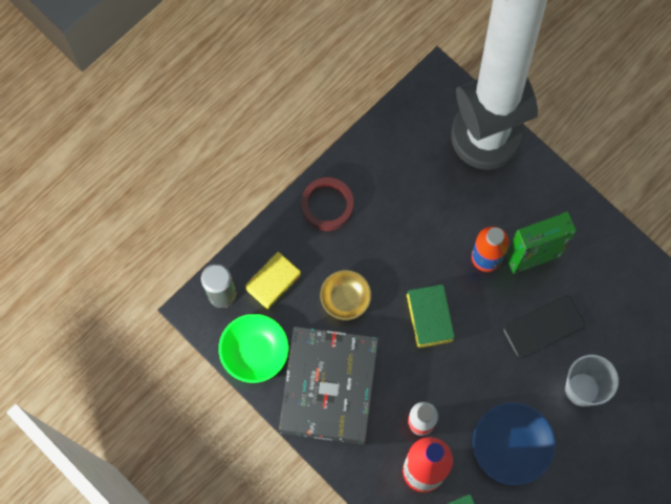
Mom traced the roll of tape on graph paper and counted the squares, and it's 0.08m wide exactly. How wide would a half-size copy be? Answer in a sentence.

It works out to 0.04m.

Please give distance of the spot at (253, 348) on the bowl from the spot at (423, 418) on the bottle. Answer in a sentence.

It comes to 0.3m.

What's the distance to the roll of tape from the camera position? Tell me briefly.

2.11m from the camera.

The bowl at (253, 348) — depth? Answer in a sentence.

The depth is 2.06m.

